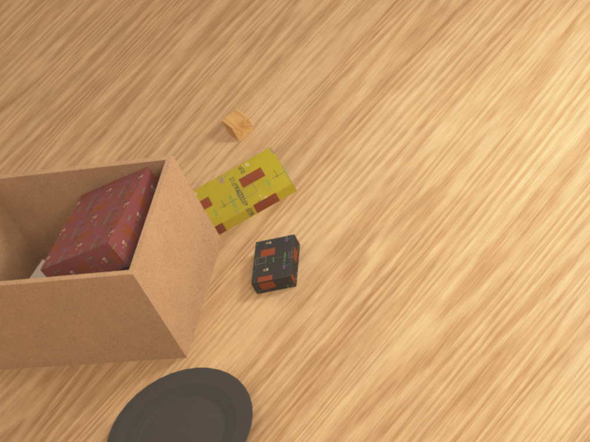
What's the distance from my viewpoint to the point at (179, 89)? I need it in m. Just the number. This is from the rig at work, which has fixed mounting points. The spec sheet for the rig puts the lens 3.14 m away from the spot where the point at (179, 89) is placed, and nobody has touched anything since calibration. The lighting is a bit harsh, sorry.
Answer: 3.14
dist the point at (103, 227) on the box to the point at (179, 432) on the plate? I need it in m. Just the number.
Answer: 0.32
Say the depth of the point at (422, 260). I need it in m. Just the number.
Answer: 2.66
